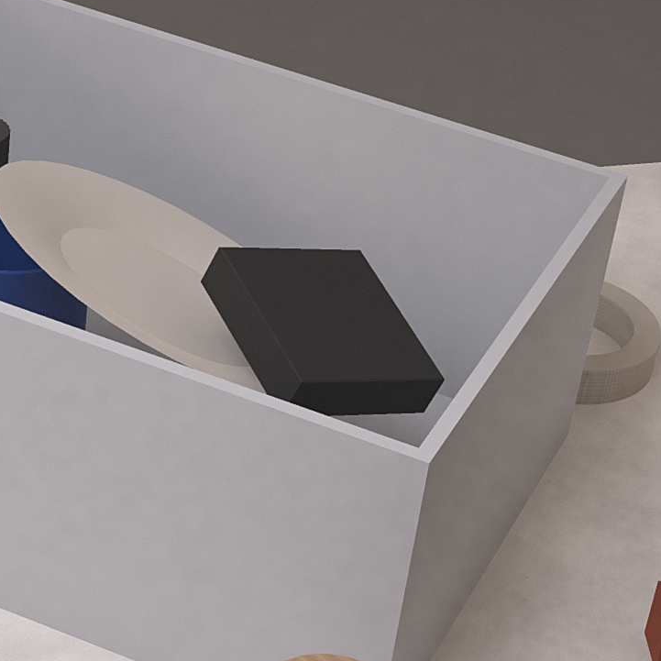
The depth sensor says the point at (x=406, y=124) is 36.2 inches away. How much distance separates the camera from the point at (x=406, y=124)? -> 36.2 inches
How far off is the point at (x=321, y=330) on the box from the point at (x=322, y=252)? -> 1.9 inches
